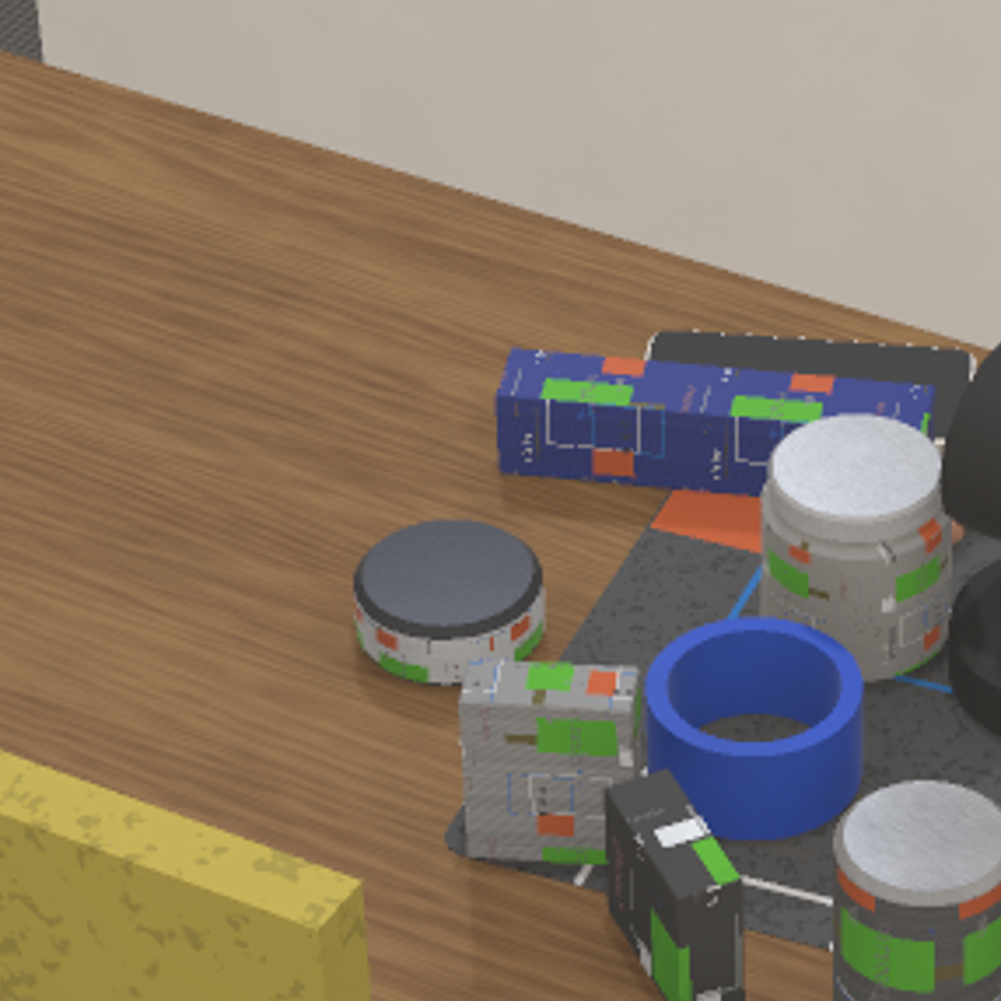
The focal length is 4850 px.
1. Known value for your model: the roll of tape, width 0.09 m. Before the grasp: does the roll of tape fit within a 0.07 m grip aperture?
nope
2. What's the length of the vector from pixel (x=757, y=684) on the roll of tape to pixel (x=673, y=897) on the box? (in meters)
approx. 0.2 m
